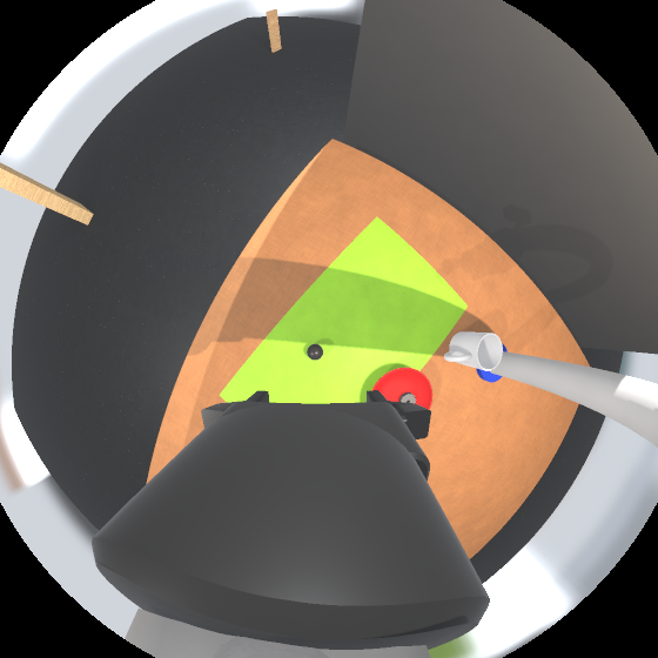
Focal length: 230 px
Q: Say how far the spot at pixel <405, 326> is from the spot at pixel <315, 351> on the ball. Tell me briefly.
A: Straight line: 17 cm.
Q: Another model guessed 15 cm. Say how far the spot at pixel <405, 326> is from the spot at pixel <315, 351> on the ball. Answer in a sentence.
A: It's about 17 cm.
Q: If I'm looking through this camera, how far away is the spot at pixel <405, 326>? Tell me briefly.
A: Roughly 41 cm from the viewpoint.
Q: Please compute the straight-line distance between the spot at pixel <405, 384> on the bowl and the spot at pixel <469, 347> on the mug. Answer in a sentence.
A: It's about 14 cm.
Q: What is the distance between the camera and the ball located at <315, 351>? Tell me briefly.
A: Looks like 38 cm.
